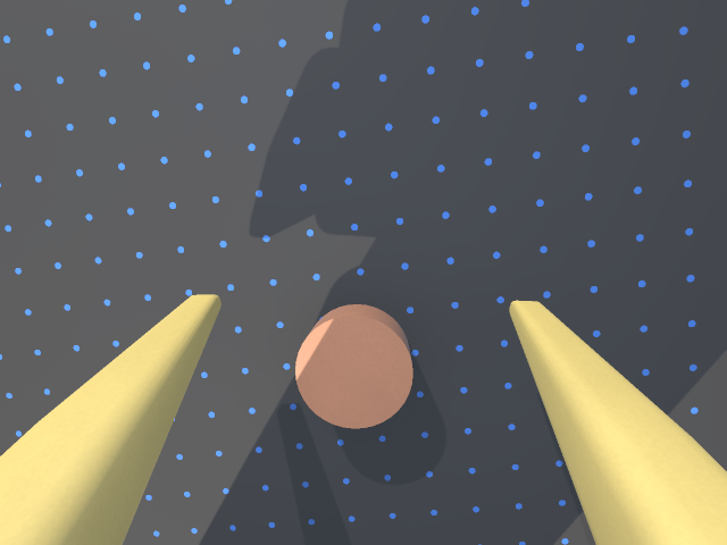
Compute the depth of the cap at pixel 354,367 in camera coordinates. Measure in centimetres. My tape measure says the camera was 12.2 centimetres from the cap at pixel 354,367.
12.2
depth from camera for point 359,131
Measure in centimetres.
12.9
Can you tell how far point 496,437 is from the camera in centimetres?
14
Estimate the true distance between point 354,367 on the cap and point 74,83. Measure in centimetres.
13.2
